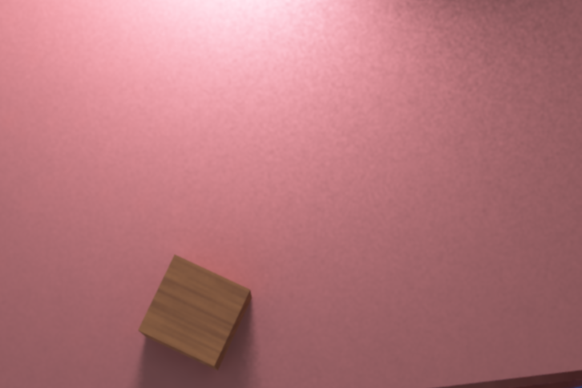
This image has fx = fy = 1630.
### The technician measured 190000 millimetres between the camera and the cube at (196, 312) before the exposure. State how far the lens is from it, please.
Roughly 641 millimetres. The 190000 millimetres figure must have the wrong number or unit.

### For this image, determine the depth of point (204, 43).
About 692 millimetres.

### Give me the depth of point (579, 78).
Maybe 690 millimetres.

